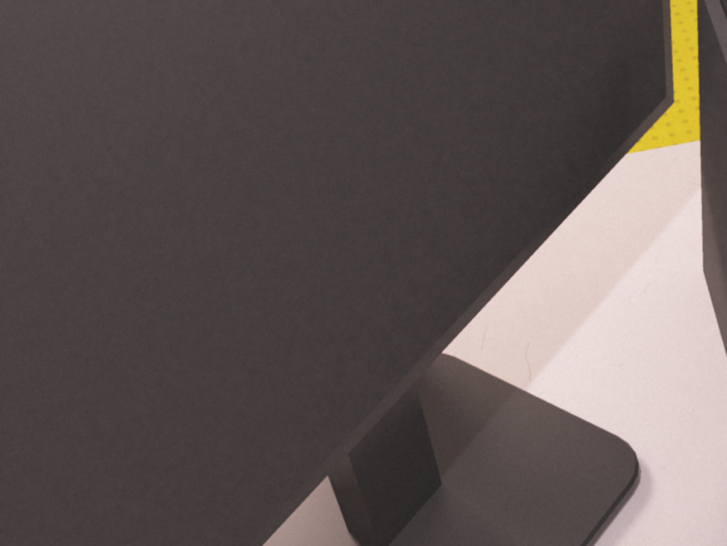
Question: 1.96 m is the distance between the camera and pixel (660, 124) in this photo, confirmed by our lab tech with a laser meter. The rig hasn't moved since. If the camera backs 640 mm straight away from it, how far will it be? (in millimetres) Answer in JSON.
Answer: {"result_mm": 2600}

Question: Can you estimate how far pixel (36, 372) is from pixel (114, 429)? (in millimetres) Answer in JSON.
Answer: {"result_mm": 52}

